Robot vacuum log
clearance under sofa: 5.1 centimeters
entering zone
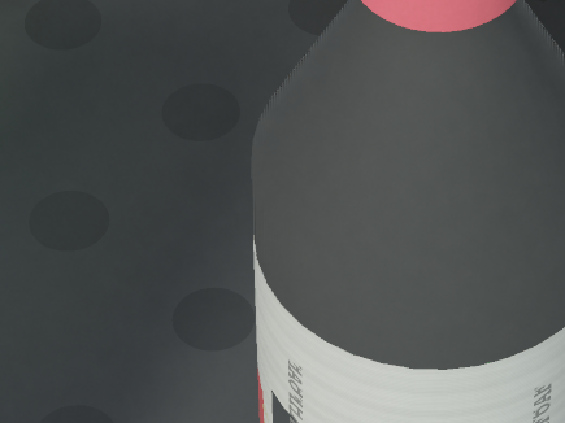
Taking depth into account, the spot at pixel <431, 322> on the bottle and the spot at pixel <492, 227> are 2.1 centimeters apart.
